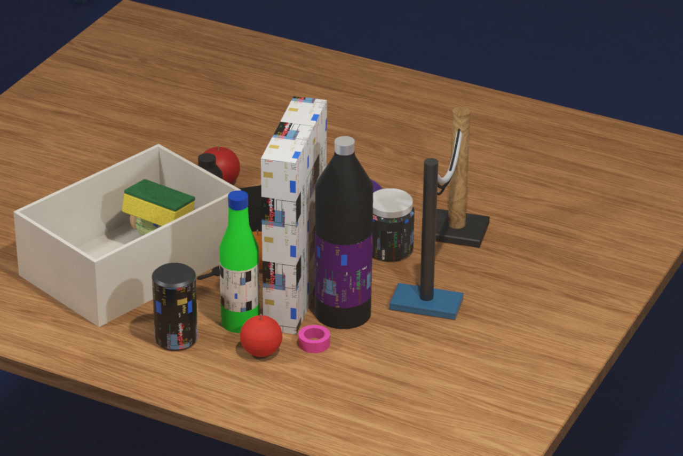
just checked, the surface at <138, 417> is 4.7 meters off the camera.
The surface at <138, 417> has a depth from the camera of 4.7 meters.
